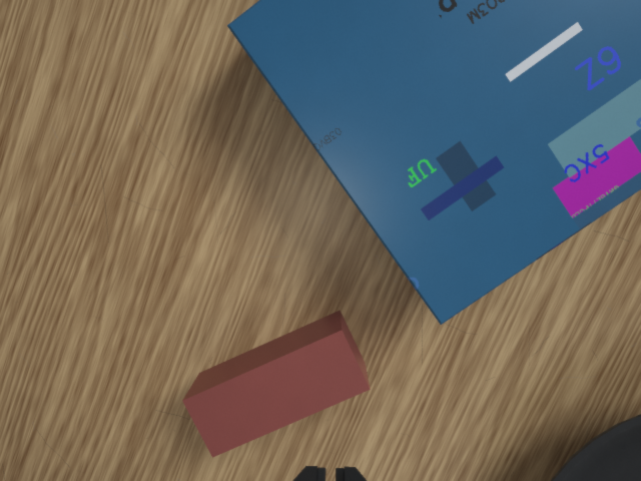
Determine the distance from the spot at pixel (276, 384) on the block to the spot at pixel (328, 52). approx 135mm
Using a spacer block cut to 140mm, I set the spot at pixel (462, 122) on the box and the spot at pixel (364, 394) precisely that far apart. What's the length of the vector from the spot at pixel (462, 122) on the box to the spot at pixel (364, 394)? Straight line: 140mm.
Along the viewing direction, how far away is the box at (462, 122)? Depth: 194mm.
